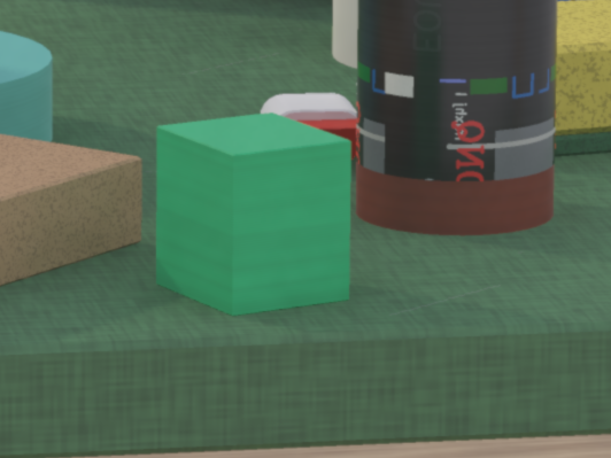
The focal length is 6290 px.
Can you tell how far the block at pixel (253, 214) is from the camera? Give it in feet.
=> Around 5.3 feet.
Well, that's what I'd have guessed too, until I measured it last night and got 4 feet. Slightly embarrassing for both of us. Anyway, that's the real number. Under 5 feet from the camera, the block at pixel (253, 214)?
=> yes
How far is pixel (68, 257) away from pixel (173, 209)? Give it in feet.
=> It comes to 0.1 feet.
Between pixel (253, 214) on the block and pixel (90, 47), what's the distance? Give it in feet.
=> Straight line: 0.8 feet.
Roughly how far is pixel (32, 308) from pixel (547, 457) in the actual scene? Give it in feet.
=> 7 feet
